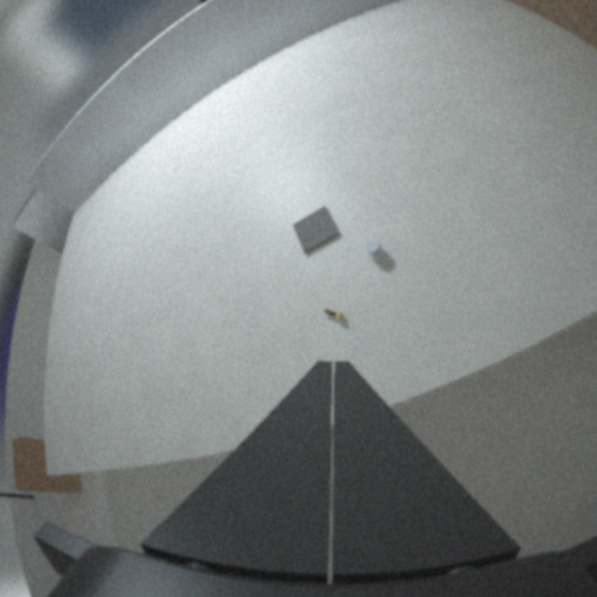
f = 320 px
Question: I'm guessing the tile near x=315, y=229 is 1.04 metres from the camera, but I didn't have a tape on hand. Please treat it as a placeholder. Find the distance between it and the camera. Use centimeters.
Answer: 49.9cm

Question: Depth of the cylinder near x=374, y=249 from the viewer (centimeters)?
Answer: 42.3cm

